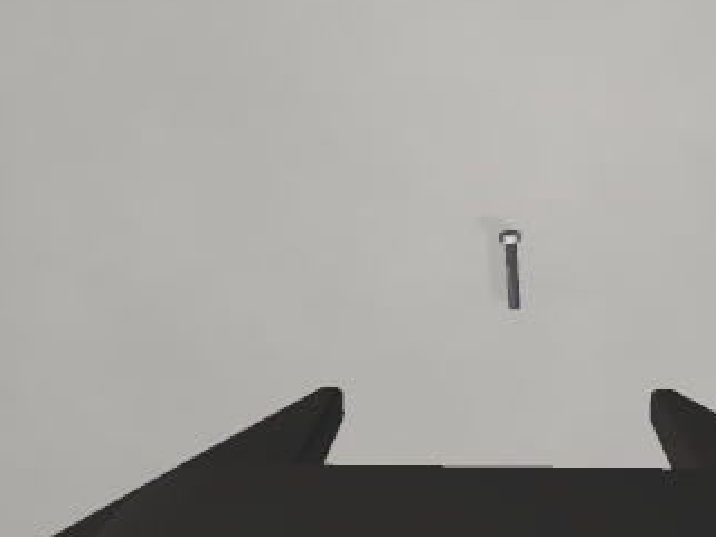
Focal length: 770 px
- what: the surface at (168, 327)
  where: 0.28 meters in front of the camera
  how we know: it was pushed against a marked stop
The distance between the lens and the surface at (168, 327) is 0.28 meters.
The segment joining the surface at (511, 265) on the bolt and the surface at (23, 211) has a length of 0.165 meters.
